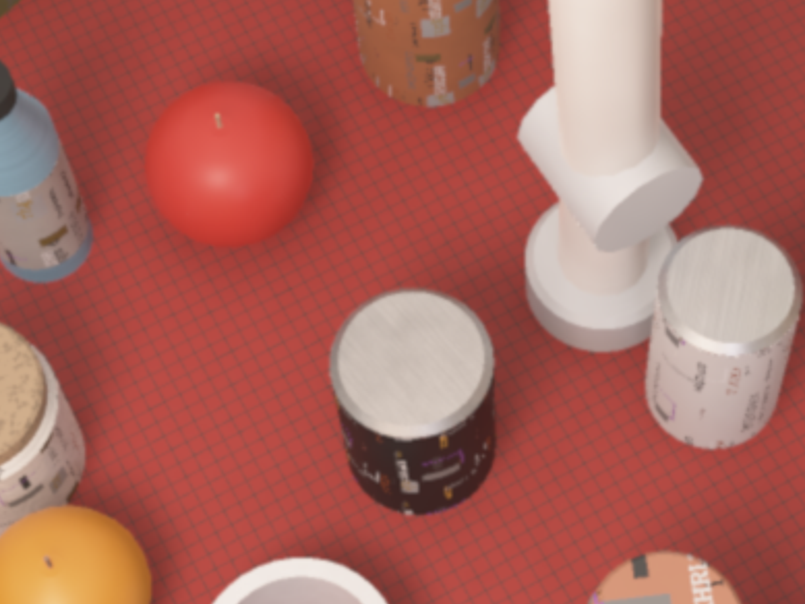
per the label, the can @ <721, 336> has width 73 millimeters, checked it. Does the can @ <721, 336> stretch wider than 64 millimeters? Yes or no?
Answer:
yes
